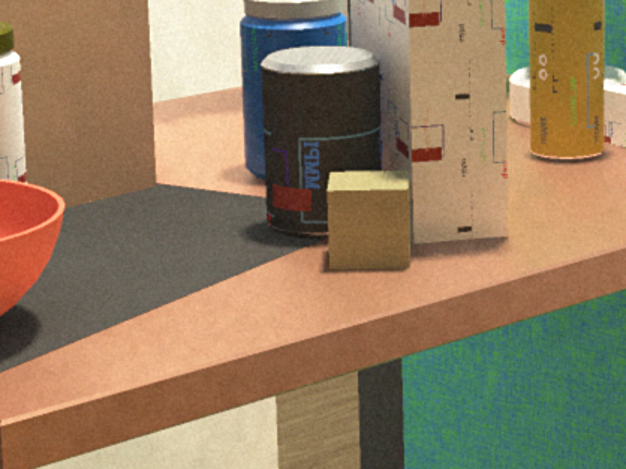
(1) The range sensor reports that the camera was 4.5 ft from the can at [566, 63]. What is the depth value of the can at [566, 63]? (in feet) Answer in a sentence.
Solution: The depth is 4.5 ft.
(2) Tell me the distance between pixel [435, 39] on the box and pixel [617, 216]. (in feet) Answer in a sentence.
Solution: I get 0.5 ft.
